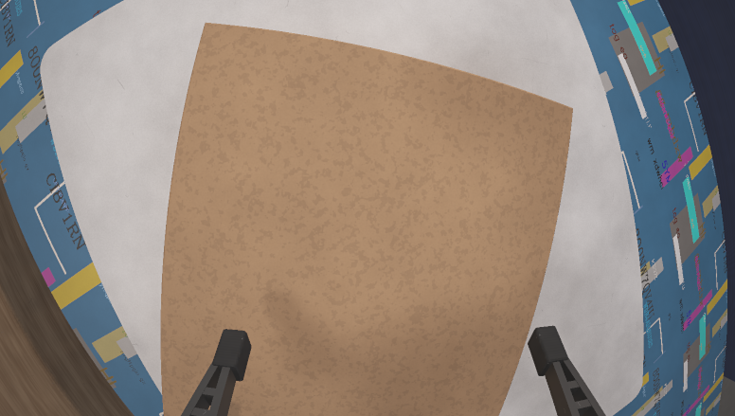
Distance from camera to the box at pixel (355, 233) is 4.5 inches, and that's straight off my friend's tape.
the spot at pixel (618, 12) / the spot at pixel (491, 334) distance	7.7 inches
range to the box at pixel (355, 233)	4.5 inches
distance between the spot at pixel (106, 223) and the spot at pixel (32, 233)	2 inches
